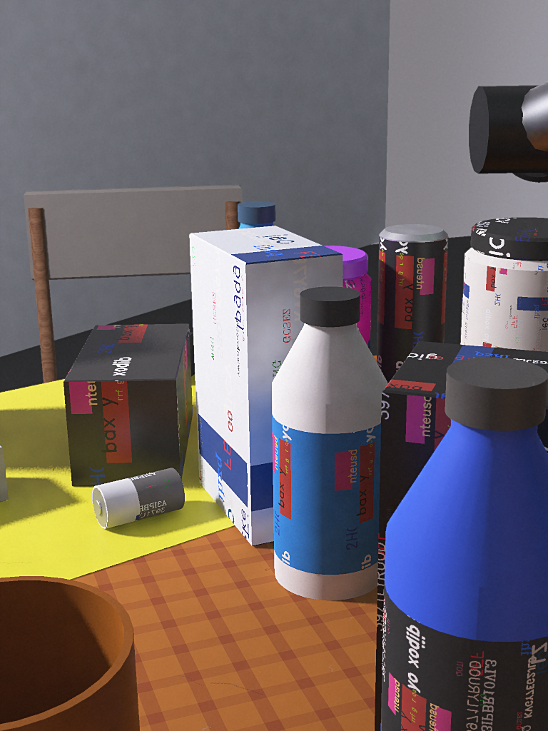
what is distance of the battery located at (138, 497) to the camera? About 592mm.
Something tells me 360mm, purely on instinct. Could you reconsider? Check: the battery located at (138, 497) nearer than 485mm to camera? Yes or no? No.
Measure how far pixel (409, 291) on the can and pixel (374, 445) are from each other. About 285mm.
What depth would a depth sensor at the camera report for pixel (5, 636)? About 363mm.
